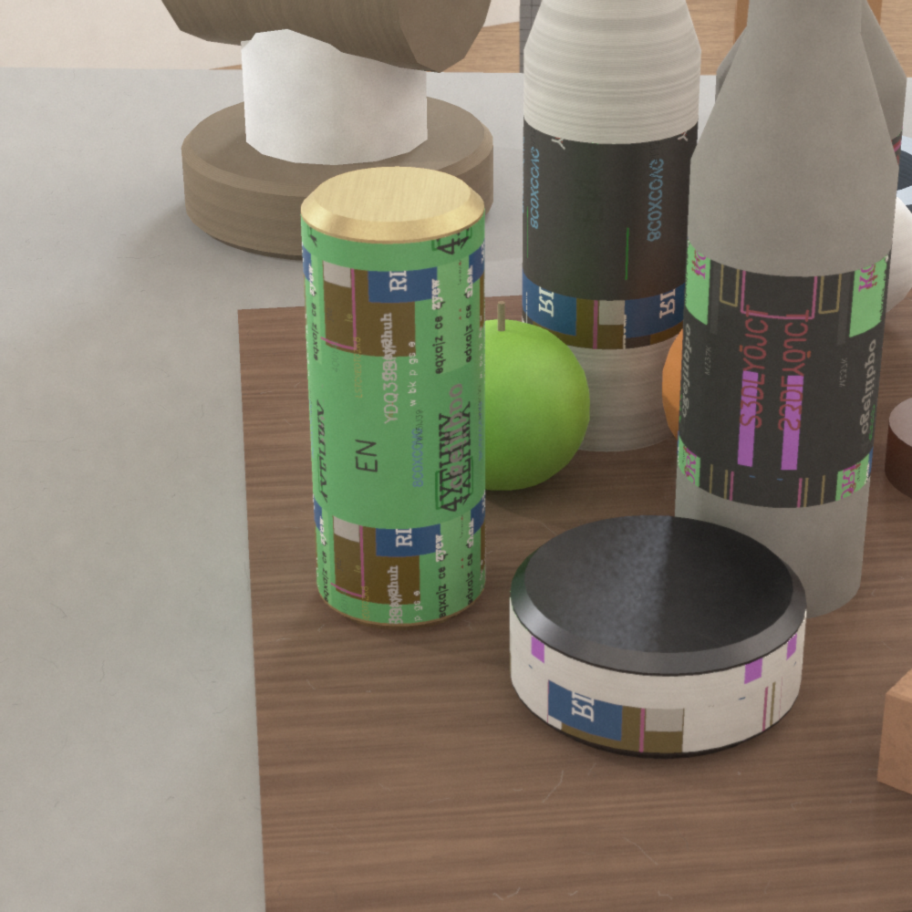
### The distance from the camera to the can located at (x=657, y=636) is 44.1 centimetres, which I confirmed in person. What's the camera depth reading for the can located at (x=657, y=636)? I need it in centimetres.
44.1 cm.

